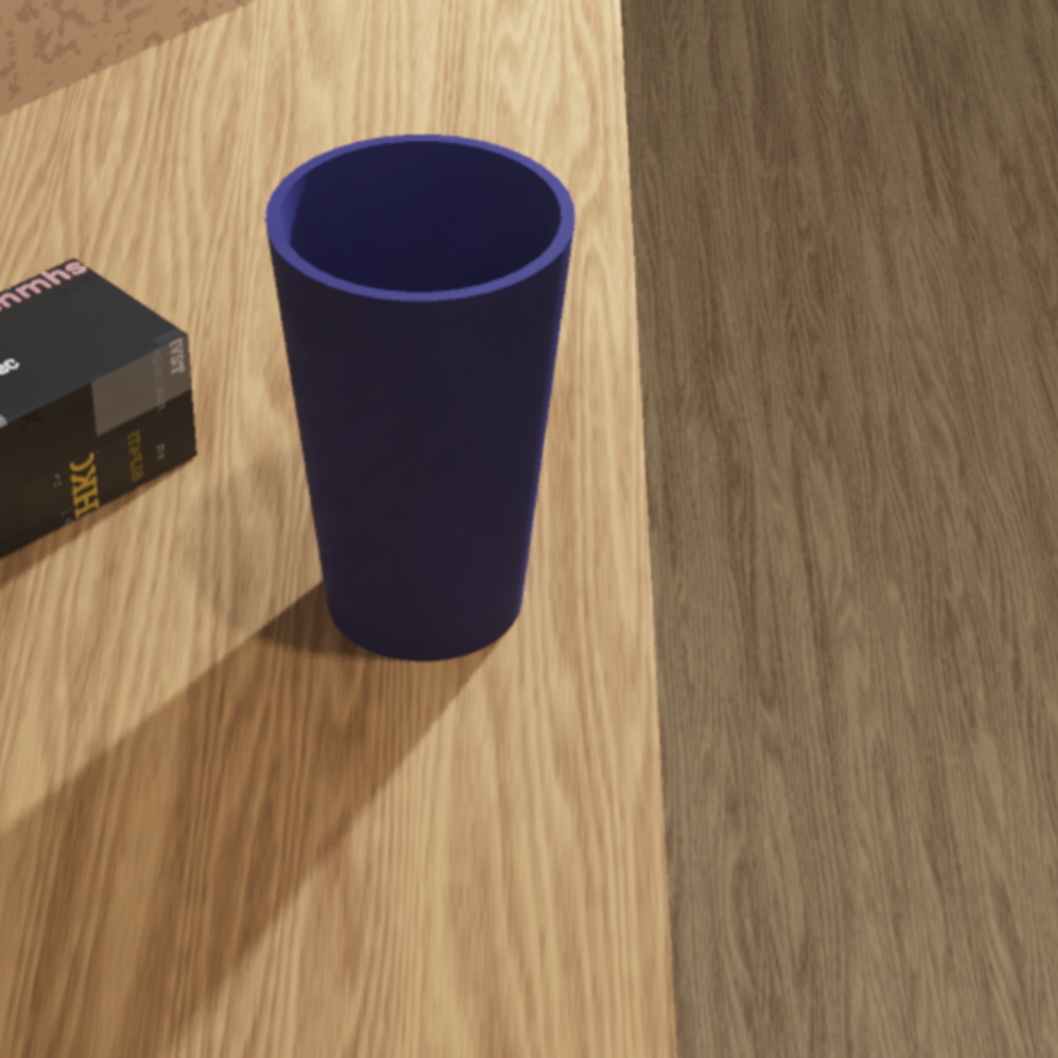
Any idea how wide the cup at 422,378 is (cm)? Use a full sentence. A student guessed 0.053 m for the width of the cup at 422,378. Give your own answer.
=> Measured across, the cup at 422,378 comes to 5.6 centimeters.
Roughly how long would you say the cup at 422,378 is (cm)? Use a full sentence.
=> The true length of the cup at 422,378, not its pixel size, is 11.6 centimeters.
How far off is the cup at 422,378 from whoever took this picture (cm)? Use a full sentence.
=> The depth of the cup at 422,378 is 58.6 centimeters.
